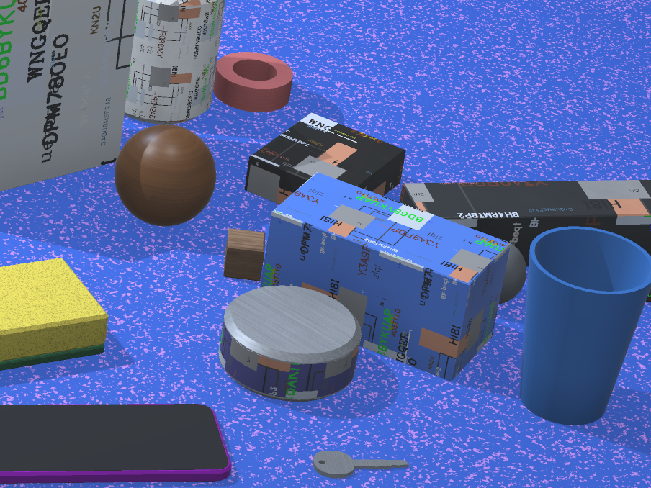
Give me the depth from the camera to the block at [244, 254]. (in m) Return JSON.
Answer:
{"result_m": 2}
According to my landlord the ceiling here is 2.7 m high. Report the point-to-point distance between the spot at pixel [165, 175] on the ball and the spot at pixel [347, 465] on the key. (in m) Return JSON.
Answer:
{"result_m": 0.27}
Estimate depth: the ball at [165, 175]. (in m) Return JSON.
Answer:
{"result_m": 2.01}
